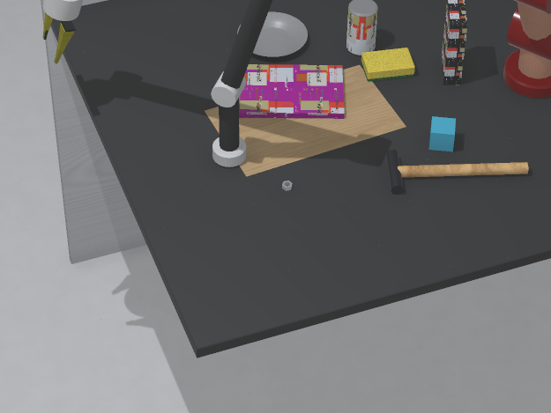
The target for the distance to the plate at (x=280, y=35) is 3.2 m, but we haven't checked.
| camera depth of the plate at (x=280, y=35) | 3.83 m |
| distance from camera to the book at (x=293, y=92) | 3.67 m |
